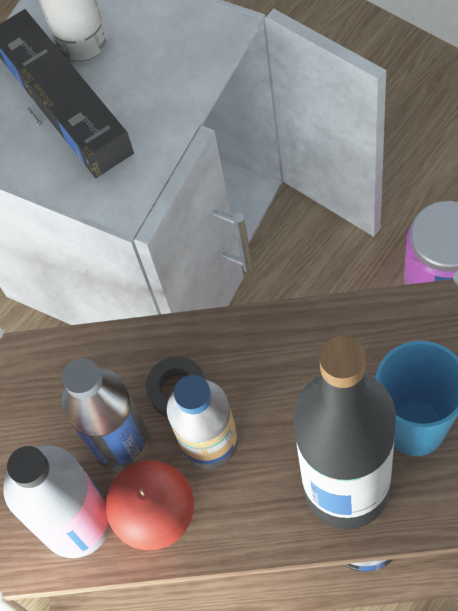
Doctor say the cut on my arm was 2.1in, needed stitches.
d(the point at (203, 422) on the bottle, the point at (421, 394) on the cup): 8.2in
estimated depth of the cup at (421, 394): 40.4in
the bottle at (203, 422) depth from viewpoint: 37.4in
